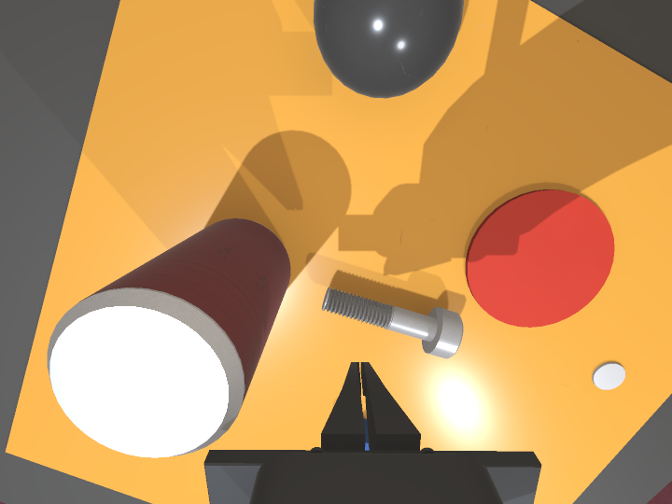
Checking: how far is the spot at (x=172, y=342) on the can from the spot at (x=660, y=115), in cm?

27.6

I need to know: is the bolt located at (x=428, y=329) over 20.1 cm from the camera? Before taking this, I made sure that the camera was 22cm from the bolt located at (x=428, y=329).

Yes

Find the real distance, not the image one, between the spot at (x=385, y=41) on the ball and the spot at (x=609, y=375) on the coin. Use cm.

27.2

